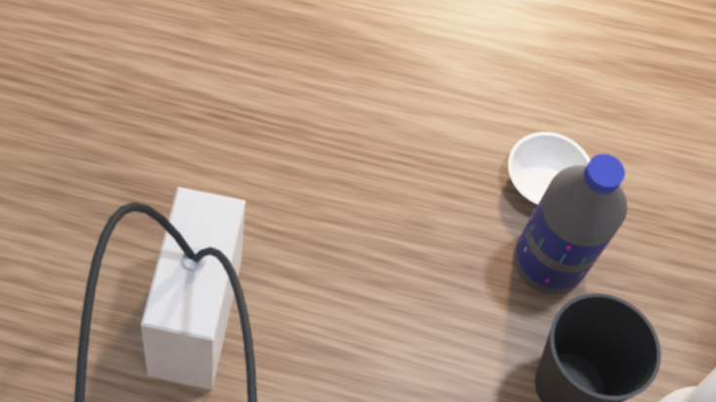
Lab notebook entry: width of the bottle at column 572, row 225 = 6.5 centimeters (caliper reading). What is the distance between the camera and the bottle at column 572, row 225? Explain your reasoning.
Real size = 6.5 cm (from the question)
Edges: (539, 202), (607, 243)
Size in the image = √((607 − 539)² + (243 − 202)²) = 79 px
Focal length ≈ 1200 px
Distance from the camera = focal length × real size / size in the image = 1200 × 6.5 / 79 = 98.7 cm
